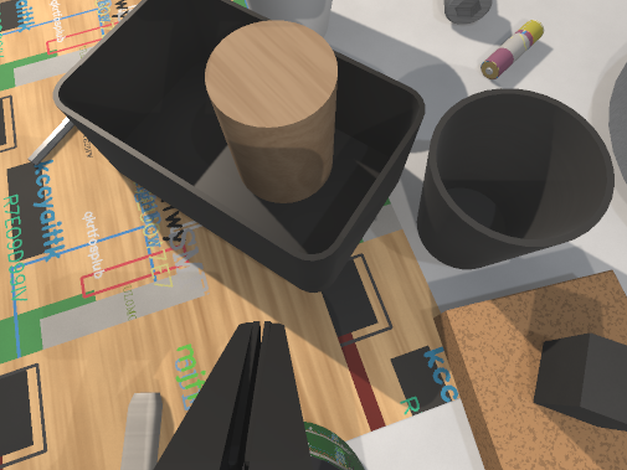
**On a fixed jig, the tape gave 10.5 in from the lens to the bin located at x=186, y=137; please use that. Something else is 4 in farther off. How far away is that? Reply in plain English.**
Going by the figure you gave, it's 14.5 in.

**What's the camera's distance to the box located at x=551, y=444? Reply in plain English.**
That's 7.3 in.

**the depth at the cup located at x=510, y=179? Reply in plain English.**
The camera is 9 in from the cup located at x=510, y=179.

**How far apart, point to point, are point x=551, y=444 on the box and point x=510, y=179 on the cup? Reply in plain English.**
I get 5 in.

